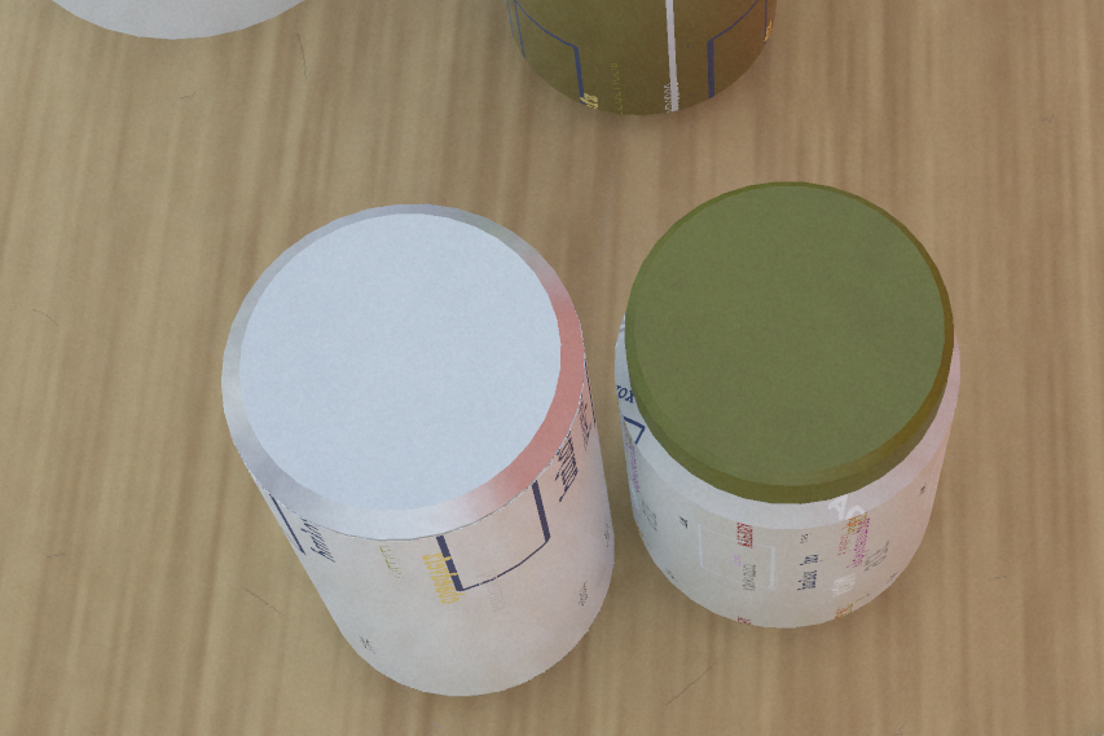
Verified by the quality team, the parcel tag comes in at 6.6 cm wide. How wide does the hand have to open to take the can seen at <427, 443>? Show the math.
Depth ≈ 42.6 cm
Edges: (285, 533), (585, 361)
Span in pixels = √((585 - 285)² + (533 - 361)²) = 346 px
Focal length ≈ 2340 px
Physical span = depth × span in pixels / focal length = 42.6 × 346 / 2340 = 6.3 cm
